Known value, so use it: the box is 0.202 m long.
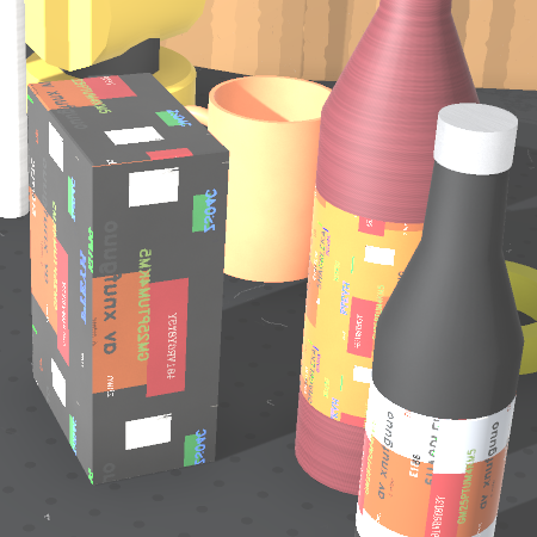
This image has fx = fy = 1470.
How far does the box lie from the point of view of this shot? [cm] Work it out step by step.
True span ≈ 20.2 cm (from the question)
Opposite edges: (126, 74), (135, 475)
Span in pixels = sqrt((135 - 126)^2 + (475 - 74)^2) = 401 px
Depth = focal length * true span / span in pixels = 1470 * 20.2 / 401 = 74.0 cm
